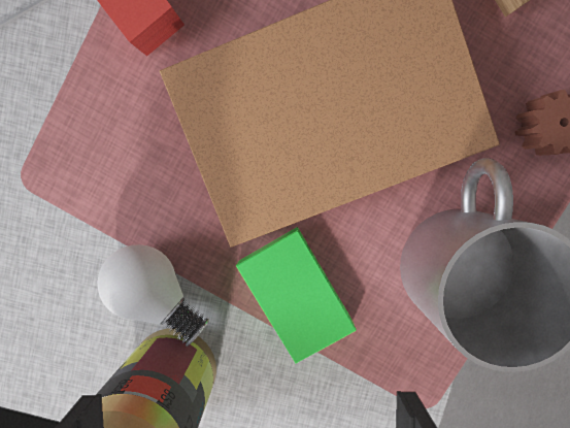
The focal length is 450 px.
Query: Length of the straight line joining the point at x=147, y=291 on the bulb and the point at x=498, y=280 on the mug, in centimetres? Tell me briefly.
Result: Looks like 25.9 centimetres.
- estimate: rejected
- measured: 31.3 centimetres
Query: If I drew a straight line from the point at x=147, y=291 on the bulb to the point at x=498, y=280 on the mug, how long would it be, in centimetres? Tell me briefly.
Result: 31.3 centimetres
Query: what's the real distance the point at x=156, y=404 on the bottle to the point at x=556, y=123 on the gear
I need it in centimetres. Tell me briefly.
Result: 38.1 centimetres
